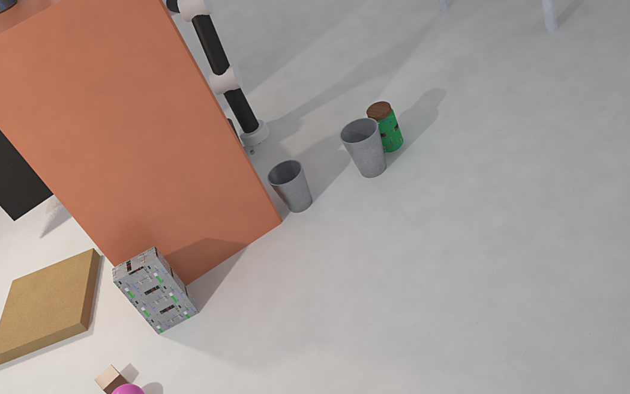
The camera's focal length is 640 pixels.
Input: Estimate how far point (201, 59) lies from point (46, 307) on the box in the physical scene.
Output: 1.106 metres
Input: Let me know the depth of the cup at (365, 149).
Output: 1.379 metres
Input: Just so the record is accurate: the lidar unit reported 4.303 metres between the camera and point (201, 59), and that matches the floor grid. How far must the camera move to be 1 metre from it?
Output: 3.303 metres
